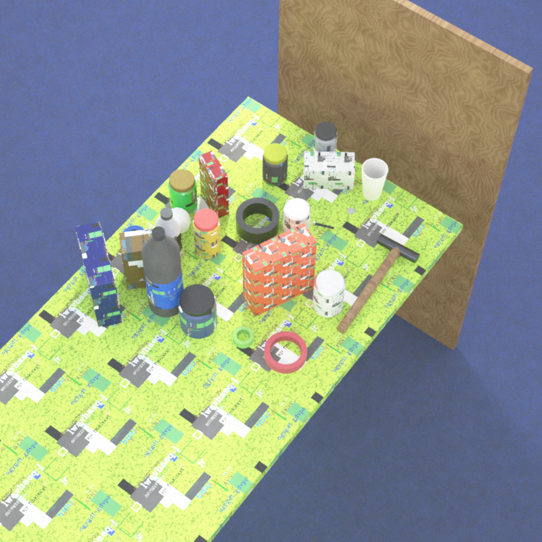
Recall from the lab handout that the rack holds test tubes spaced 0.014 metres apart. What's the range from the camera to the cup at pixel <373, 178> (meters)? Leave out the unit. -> 3.29
